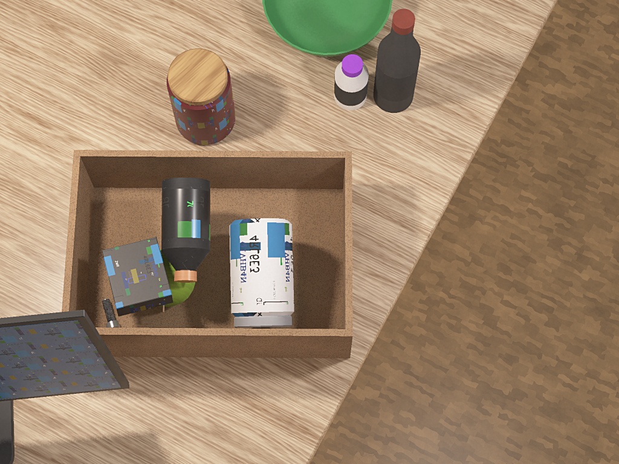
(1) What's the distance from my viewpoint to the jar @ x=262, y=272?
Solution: about 168 centimeters
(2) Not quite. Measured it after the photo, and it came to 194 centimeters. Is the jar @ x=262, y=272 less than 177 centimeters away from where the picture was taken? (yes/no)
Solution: no
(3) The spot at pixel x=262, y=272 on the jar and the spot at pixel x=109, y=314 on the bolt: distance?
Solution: about 28 centimeters
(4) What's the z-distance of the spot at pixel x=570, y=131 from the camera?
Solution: about 307 centimeters
